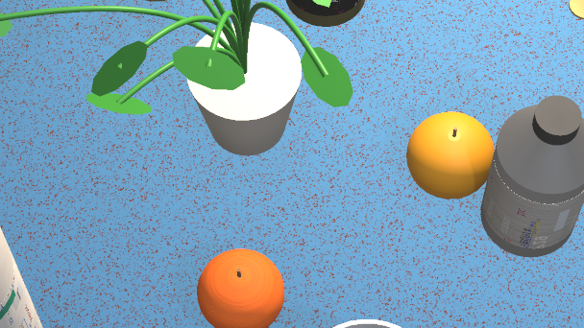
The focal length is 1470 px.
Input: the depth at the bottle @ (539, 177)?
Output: Approximately 38 inches.
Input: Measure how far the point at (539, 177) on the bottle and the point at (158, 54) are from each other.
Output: Approximately 13.1 inches.
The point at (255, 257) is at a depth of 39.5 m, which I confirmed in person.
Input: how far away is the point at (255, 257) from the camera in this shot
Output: Roughly 39.5 inches. The 39.5 m figure must have the wrong number or unit.
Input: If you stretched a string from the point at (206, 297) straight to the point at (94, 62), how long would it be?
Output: Approximately 9.5 inches.
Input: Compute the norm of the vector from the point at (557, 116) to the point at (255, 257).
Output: Approximately 8.9 inches.
